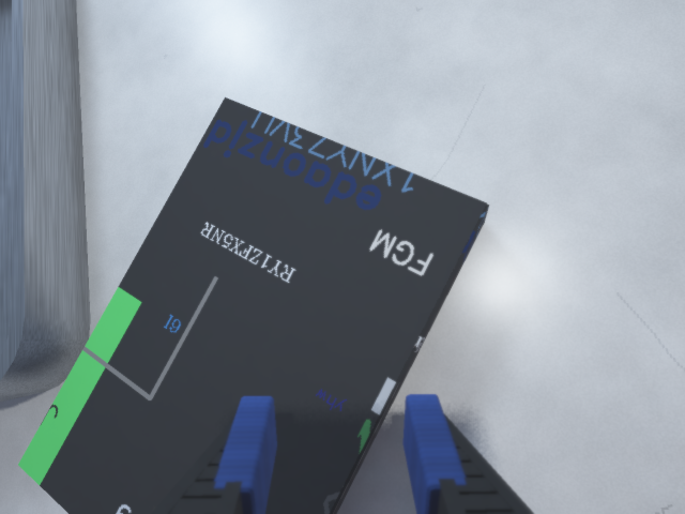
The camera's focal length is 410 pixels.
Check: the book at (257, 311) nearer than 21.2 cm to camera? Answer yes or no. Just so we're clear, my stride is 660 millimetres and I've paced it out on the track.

yes

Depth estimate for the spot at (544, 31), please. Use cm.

18.2

